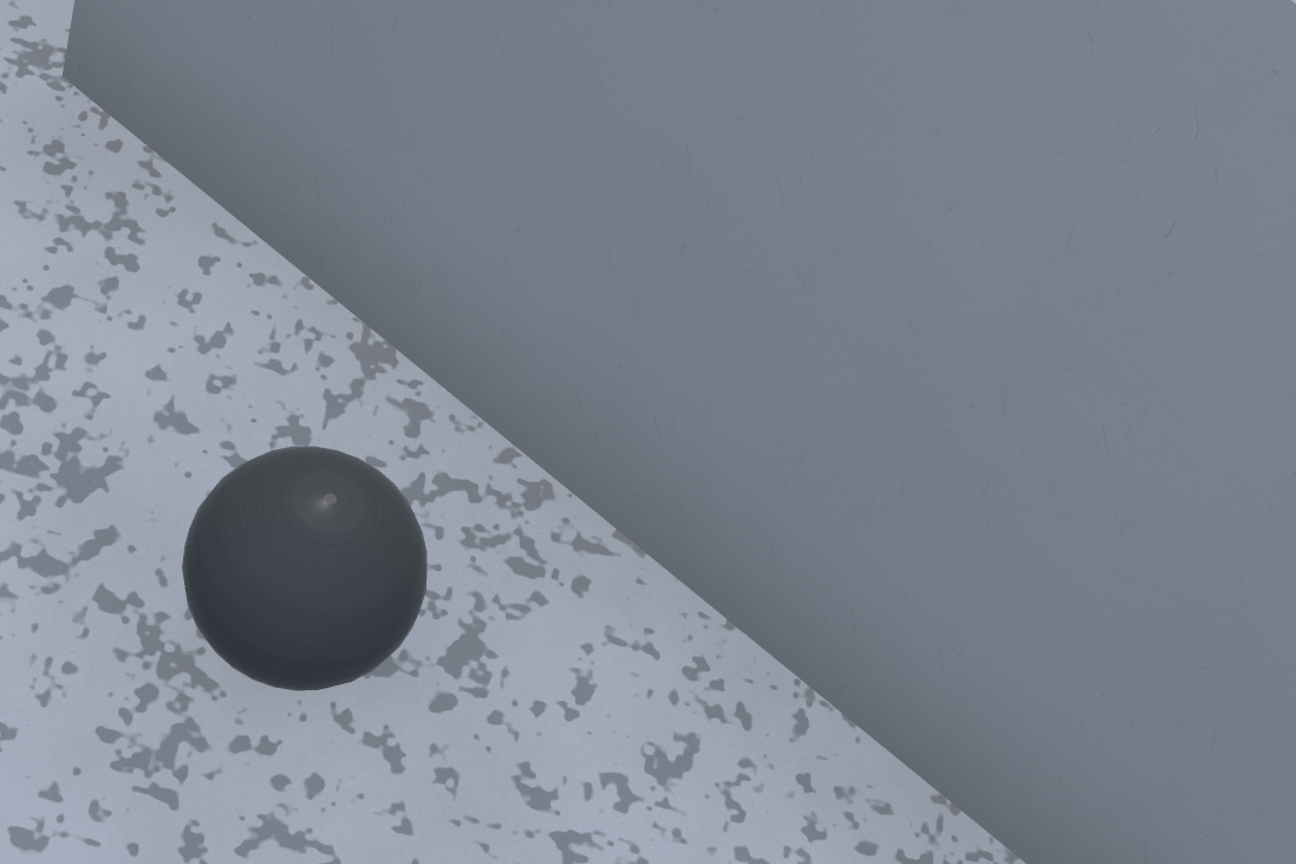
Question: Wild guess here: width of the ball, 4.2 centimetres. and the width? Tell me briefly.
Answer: roughly 3.9 centimetres

